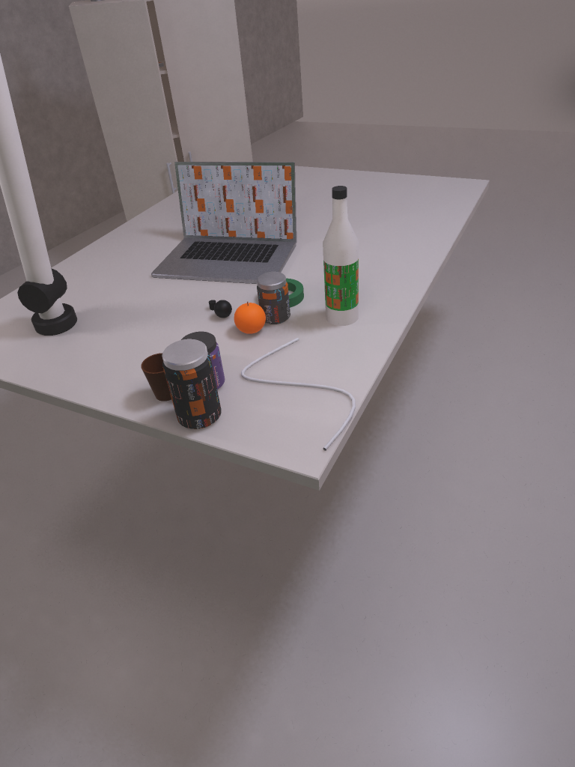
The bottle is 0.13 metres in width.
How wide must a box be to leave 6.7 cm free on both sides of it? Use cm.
26.4
